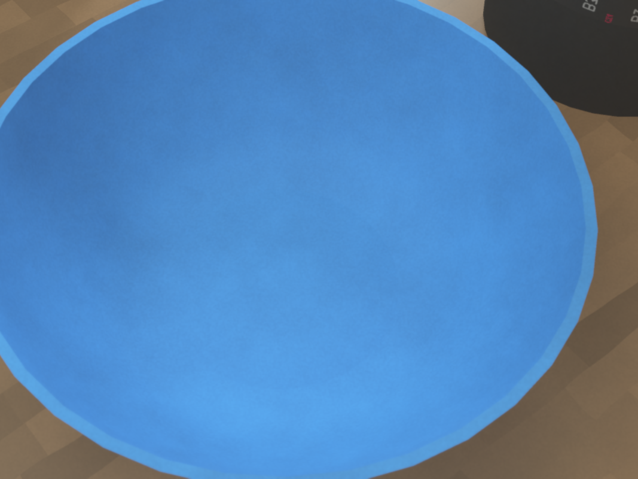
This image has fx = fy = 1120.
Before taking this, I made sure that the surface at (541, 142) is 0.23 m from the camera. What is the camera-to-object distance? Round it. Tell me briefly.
The distance between the lens and the surface at (541, 142) is 0.23 m.
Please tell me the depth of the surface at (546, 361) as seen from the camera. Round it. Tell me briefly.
The surface at (546, 361) has a depth from the camera of 0.2 m.
